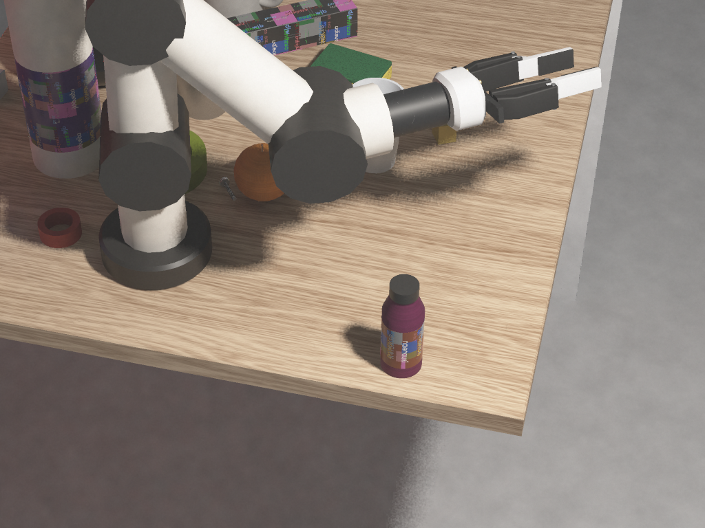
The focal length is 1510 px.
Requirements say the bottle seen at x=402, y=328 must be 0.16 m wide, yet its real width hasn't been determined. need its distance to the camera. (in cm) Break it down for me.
Physical span ≈ 4.2 cm
Opposite edges: (381, 325), (423, 326)
Apparent span = sqrt((423 - 381)^2 + (326 - 325)^2) = 42 px
Depth = focal length * physical span / apparent span = 1510 * 4.2 / 42 = 151.0 cm
